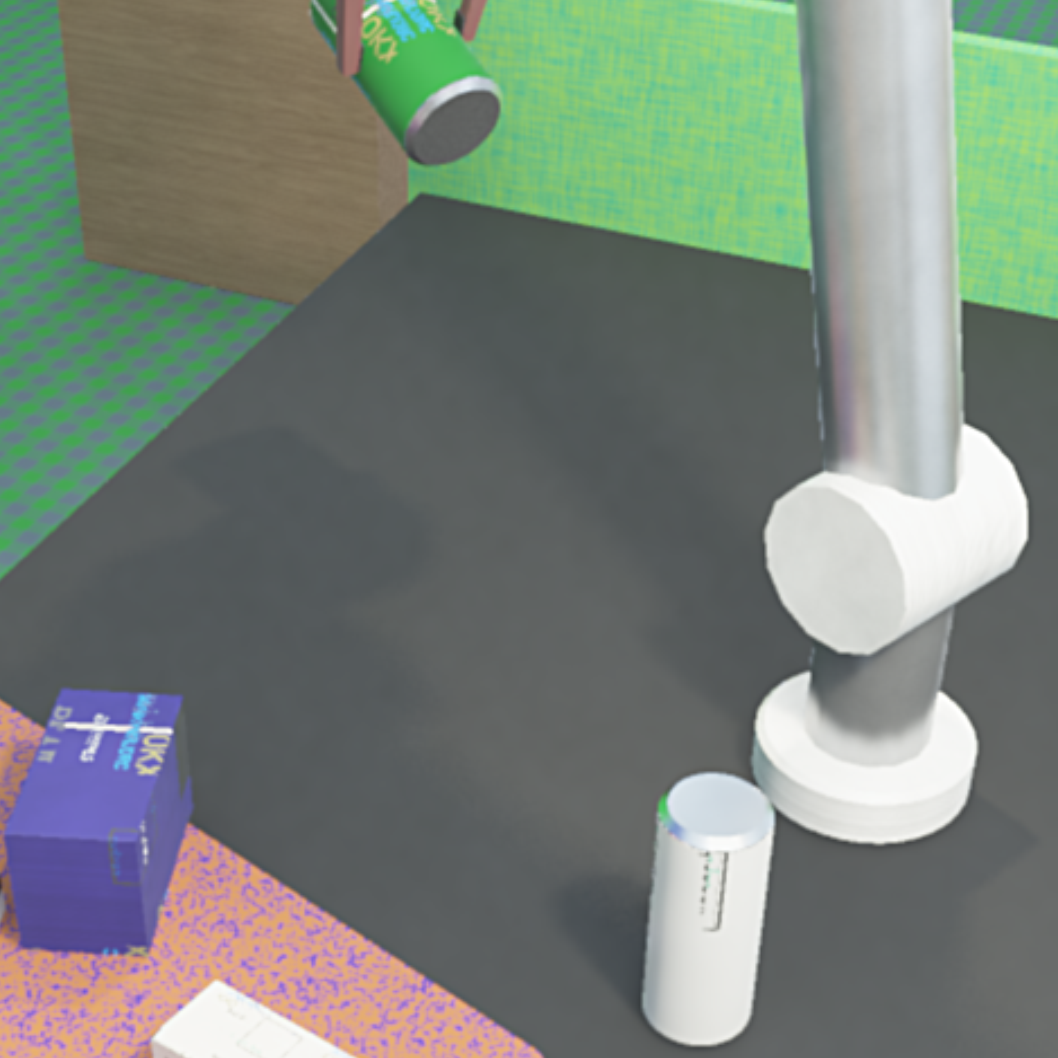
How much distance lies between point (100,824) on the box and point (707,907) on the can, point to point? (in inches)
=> 11.7
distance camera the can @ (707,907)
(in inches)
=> 37.9
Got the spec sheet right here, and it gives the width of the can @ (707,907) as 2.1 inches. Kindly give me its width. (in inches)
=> 2.1
